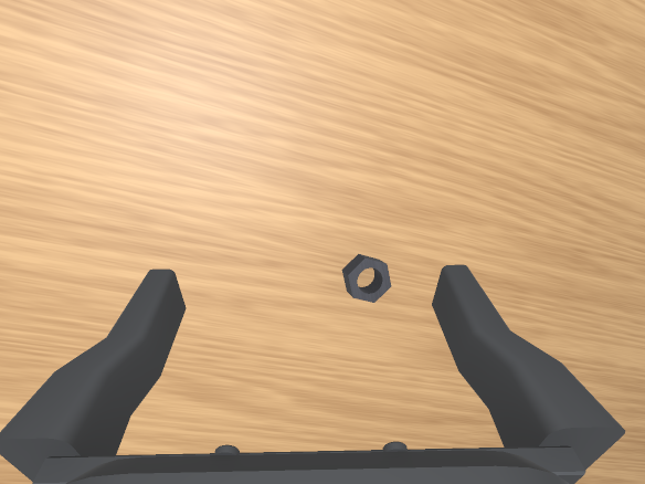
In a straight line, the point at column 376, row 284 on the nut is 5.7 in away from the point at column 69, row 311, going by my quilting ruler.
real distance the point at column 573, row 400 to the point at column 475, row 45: 6.7 in
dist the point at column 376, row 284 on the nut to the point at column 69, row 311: 5.7 in
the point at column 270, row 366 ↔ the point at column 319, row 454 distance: 5.2 in
